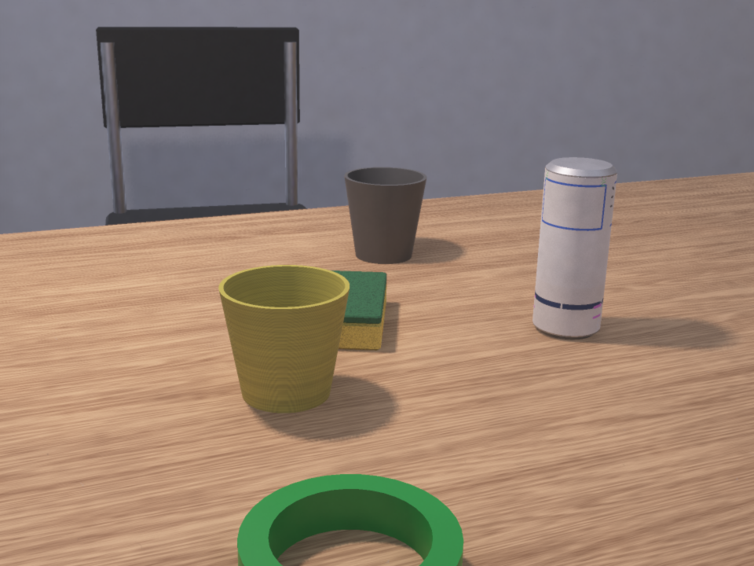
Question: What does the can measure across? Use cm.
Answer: Approximately 5.1 centimeters

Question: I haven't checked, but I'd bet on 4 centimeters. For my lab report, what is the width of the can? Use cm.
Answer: Approximately 5.1 centimeters

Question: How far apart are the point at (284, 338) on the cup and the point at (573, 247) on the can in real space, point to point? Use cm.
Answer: Approximately 24.4 centimeters

